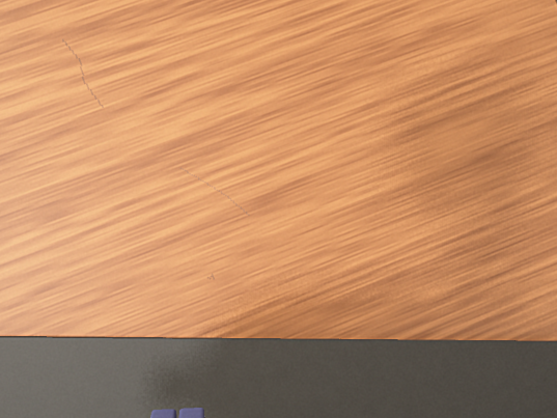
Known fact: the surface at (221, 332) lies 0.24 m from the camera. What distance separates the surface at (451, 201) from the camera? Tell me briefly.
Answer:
The depth is 0.26 m.
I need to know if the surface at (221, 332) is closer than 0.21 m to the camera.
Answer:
No
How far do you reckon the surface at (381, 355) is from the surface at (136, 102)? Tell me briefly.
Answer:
I get 0.15 m.
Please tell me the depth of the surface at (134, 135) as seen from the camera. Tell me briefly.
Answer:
0.24 m from the camera.
